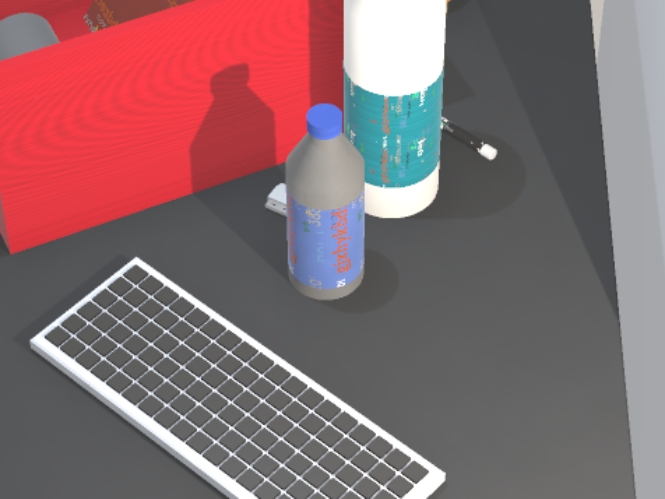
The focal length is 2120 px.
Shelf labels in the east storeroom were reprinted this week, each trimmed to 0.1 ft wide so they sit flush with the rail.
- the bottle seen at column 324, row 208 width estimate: 0.2 ft.
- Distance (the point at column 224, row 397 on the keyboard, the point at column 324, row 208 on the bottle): 0.6 ft.
